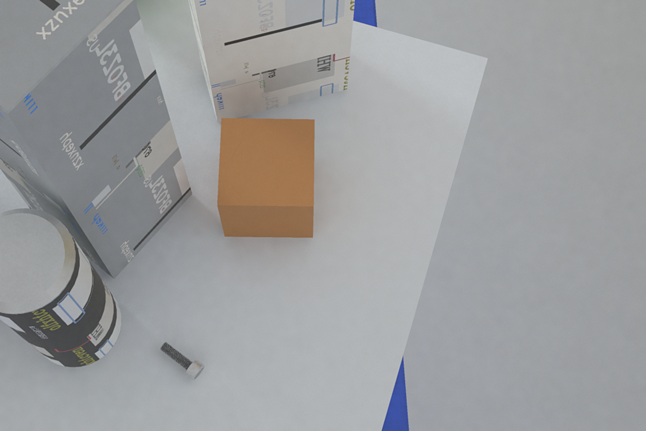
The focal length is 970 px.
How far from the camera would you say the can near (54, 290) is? 45.8 centimeters.
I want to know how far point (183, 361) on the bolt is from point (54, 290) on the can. 13.3 centimeters.
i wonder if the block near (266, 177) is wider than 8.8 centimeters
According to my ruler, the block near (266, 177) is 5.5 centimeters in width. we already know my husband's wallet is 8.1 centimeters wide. No.
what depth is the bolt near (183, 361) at 57.3 centimeters.
